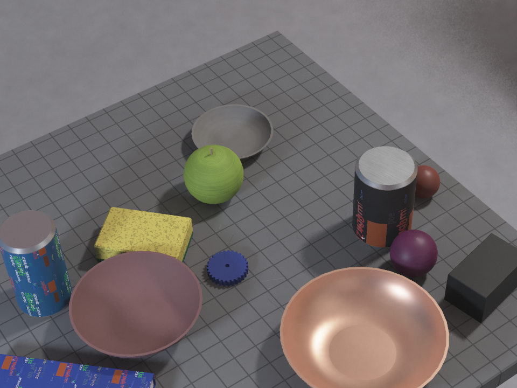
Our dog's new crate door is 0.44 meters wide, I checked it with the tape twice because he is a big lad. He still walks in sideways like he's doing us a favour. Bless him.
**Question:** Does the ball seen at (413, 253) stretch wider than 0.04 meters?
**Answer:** yes

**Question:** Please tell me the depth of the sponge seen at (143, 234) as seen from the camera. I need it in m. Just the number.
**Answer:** 1.251

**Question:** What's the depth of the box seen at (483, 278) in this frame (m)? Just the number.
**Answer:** 1.162

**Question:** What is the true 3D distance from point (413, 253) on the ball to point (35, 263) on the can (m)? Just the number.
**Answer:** 0.434

